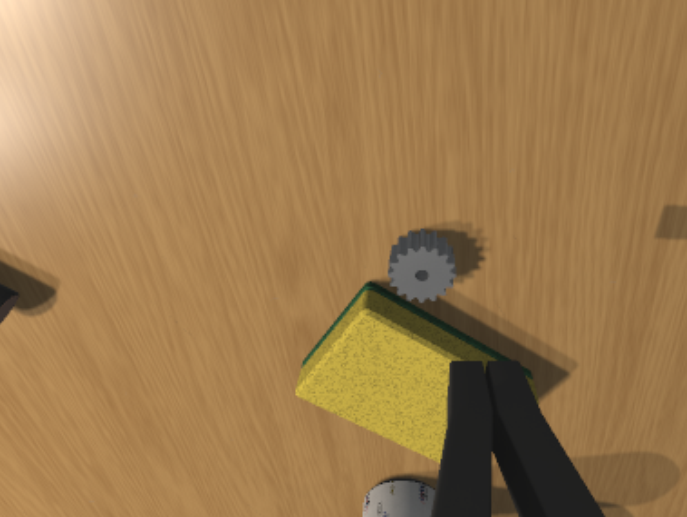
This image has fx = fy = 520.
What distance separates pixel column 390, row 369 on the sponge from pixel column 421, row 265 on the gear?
57 mm

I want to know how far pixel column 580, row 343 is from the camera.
259 mm

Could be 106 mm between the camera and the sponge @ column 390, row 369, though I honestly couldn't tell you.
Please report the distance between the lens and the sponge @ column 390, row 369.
251 mm

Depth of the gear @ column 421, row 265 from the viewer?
227 mm

